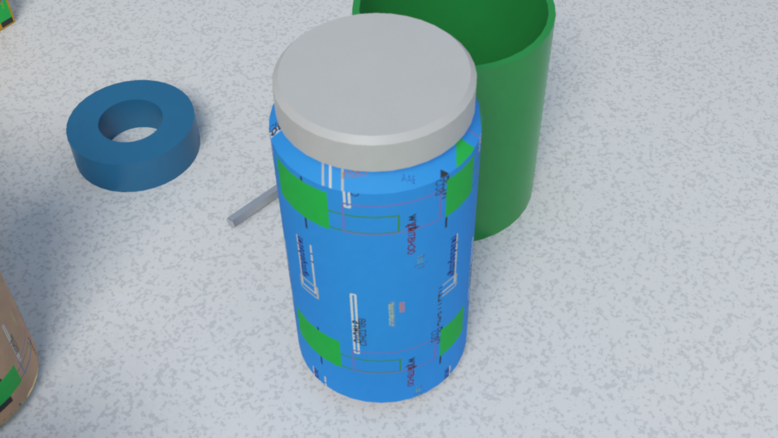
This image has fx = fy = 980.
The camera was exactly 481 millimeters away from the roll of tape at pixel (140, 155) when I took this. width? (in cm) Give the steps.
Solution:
Depth = 48.1 cm (your figure)
Endpoints: (71, 151), (195, 120)
Span in the image = √((195 − 71)² + (151 − 120)²) = 128 px
Actual span = depth × span in the image ÷ focal length = 48.1 × 128 ÷ 980 = 6.3 cm
